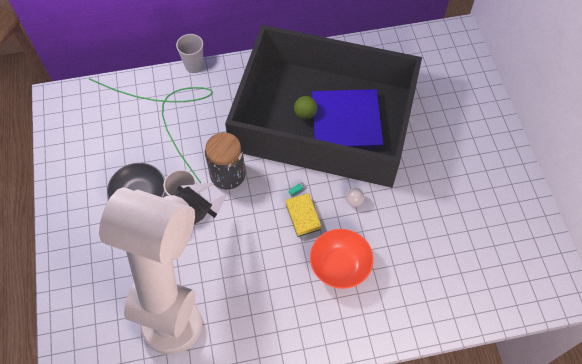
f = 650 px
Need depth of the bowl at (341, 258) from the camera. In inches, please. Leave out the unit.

56.8

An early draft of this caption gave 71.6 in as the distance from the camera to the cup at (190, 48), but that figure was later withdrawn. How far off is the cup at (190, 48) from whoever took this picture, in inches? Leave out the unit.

65.8

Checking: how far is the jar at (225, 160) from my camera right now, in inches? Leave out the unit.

55.8

